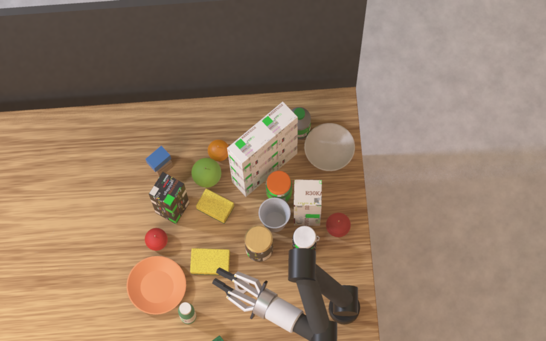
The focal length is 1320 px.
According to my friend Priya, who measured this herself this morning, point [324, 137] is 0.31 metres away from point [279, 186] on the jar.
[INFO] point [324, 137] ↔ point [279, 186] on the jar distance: 0.31 metres
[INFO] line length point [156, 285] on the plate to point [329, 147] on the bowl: 0.8 metres
